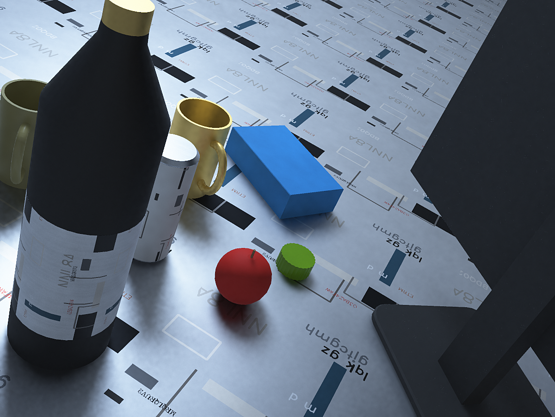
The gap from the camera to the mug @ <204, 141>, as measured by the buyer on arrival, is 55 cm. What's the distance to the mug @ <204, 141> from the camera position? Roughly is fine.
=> 55 cm
